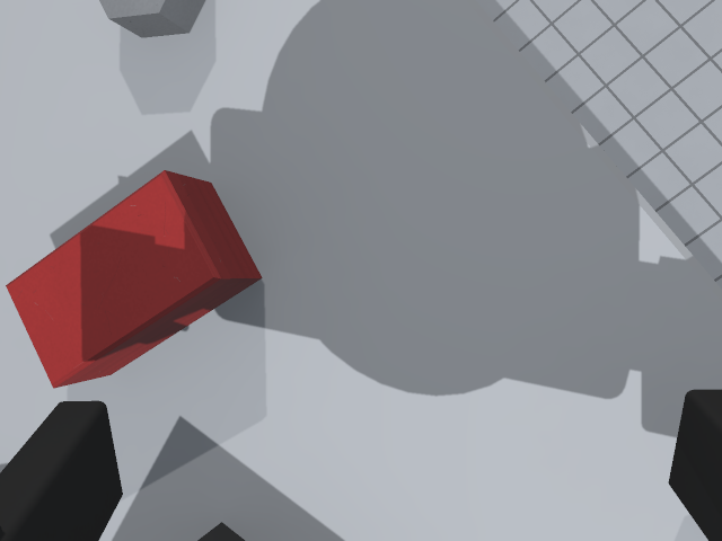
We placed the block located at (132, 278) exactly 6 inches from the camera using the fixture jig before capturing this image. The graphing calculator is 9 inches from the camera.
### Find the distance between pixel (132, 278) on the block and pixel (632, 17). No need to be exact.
around 32 inches

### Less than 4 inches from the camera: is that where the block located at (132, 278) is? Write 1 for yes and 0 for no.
0

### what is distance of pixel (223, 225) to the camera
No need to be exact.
around 6 inches

